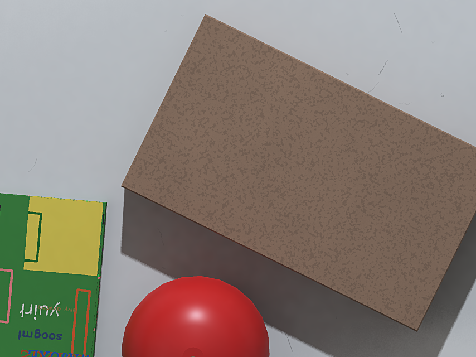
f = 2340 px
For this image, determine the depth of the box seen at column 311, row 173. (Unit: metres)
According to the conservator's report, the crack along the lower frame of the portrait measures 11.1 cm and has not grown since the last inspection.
1.33
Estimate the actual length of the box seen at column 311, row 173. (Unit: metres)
0.19
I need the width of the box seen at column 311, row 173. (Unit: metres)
0.11
